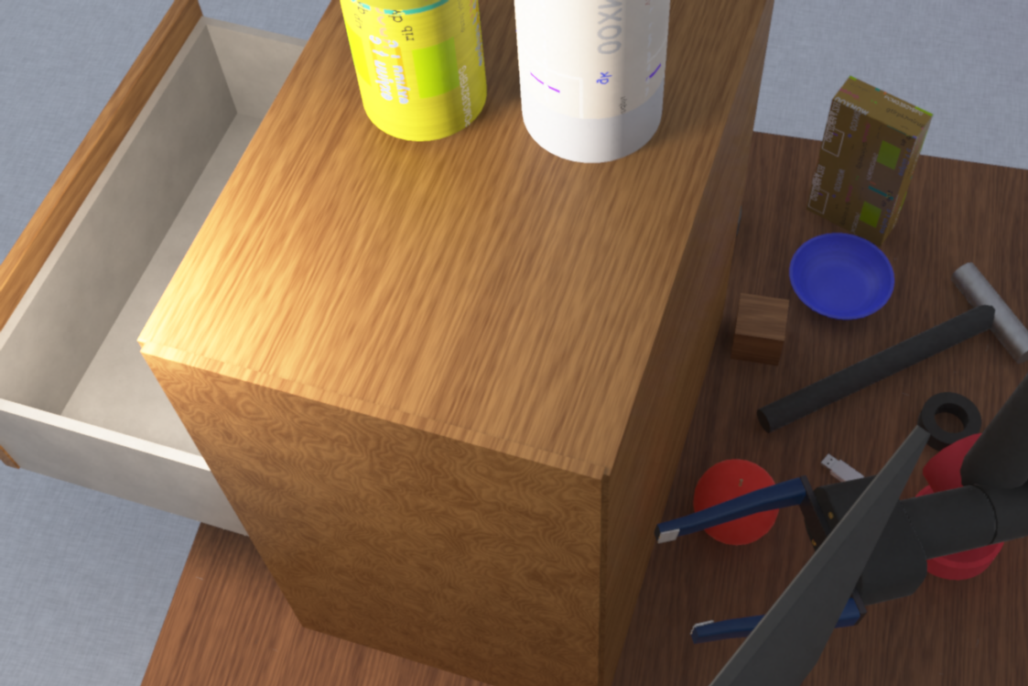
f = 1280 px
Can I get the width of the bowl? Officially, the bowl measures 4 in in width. You said it's 4 in.
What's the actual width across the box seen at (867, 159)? 3.6 in
